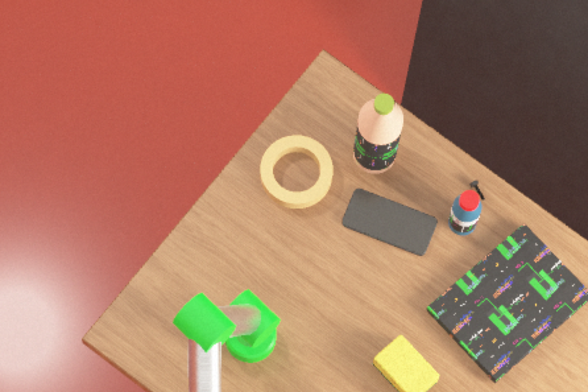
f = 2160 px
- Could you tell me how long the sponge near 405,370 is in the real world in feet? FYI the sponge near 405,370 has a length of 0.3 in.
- Roughly 0.3 ft. The 0.3 in figure must have the wrong number or unit.
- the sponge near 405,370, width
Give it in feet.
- ~0.2 ft
